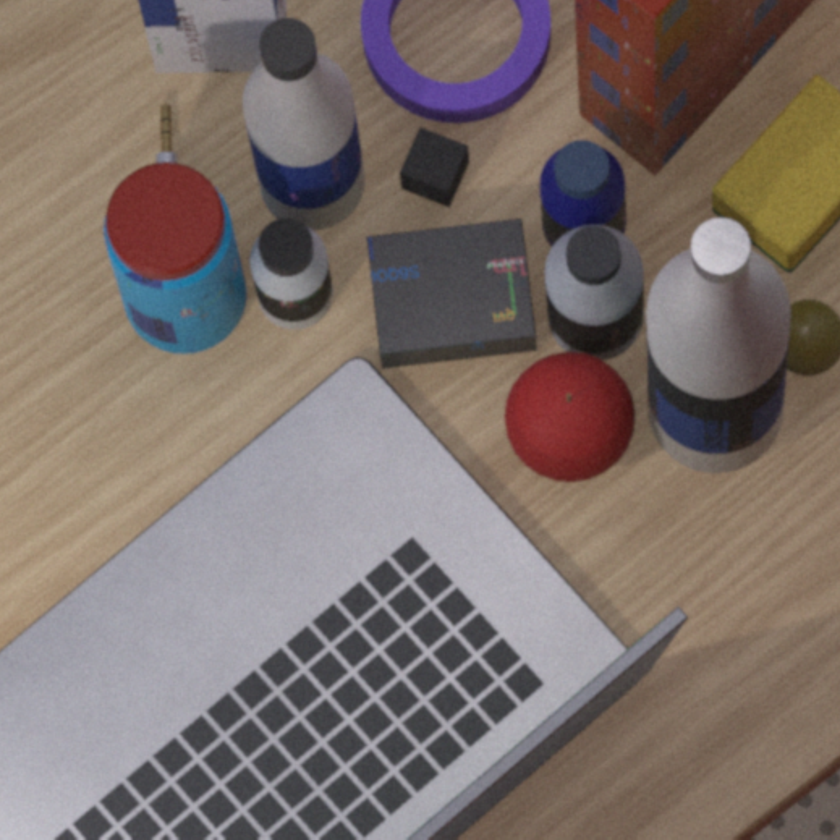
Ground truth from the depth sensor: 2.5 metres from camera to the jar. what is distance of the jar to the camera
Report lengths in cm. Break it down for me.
Distance from the camera = 250.0 cm (from the question)
Answer: 250.0 cm
